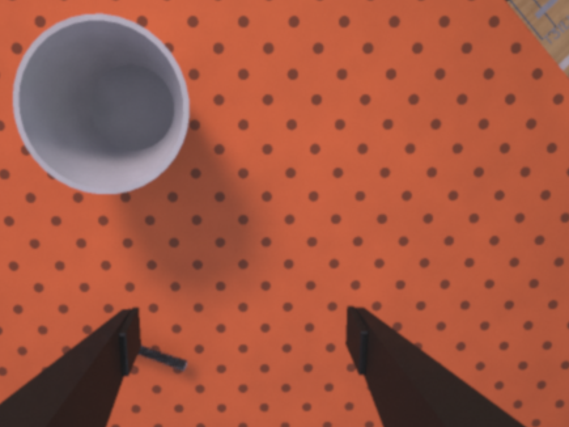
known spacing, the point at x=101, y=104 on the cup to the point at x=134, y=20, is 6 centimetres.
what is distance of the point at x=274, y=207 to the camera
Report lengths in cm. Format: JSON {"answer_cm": 37.2}
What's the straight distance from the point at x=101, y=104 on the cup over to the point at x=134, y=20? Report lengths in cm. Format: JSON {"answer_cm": 6}
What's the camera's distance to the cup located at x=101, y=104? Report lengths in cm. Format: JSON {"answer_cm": 34}
